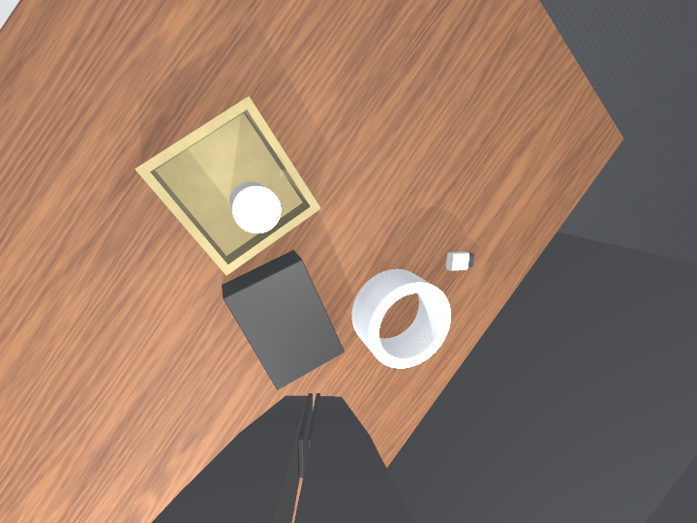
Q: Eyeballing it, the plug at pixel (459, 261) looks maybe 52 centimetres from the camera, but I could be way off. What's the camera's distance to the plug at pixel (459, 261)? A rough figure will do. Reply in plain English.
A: The camera is separated from the plug at pixel (459, 261) by 43 centimetres.
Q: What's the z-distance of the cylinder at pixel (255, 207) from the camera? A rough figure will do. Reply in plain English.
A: The depth at the cylinder at pixel (255, 207) is 29 centimetres.
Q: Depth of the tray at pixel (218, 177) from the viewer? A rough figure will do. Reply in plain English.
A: The depth of the tray at pixel (218, 177) is 32 centimetres.
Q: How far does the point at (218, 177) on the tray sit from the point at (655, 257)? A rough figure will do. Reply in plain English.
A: Going straight from the point at (218, 177) on the tray to the point at (655, 257) covers 83 centimetres.
